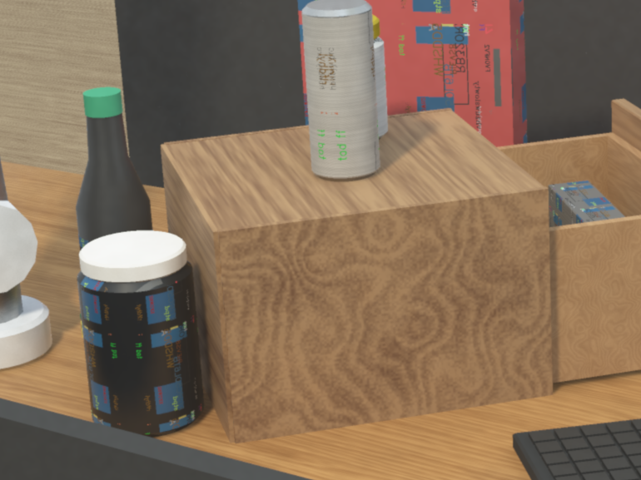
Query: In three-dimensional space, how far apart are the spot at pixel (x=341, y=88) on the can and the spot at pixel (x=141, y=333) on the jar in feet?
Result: The 3D distance between the spot at pixel (x=341, y=88) on the can and the spot at pixel (x=141, y=333) on the jar comes to 0.8 ft.
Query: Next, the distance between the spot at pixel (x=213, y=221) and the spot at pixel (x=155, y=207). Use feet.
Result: Straight-line distance, the spot at pixel (x=213, y=221) to the spot at pixel (x=155, y=207): 2 ft.
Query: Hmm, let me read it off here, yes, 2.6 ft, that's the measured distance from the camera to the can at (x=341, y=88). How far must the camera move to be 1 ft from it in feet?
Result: That comes to 1.6 ft.
